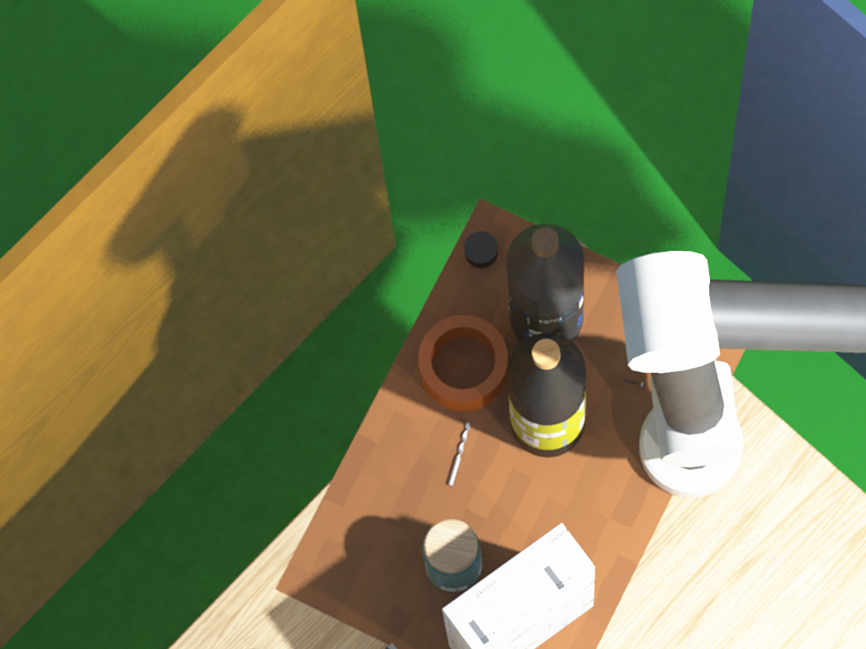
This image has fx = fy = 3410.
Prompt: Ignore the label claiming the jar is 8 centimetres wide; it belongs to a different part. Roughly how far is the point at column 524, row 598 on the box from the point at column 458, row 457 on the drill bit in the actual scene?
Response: It's about 32 centimetres.

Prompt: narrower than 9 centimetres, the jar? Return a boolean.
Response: true

